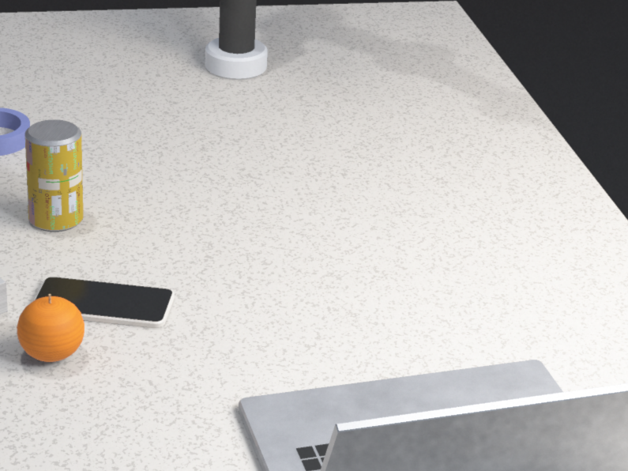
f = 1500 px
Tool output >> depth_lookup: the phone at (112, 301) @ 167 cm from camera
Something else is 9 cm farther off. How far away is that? 176 cm.
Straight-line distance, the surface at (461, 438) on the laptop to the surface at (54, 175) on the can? 72 cm.
